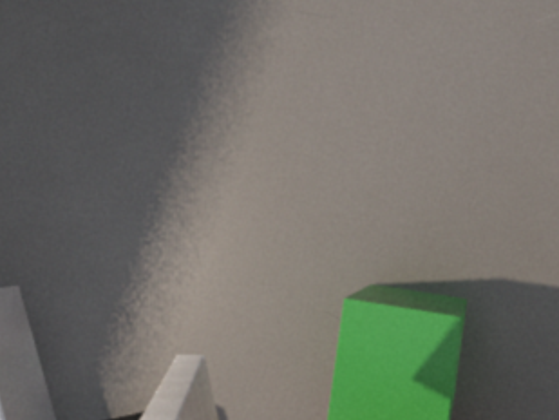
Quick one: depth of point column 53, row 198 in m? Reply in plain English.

0.26m or so.

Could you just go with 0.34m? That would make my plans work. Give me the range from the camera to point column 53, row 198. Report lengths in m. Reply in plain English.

It's 0.26m away.

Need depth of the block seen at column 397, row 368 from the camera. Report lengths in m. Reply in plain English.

Roughly 0.173m.

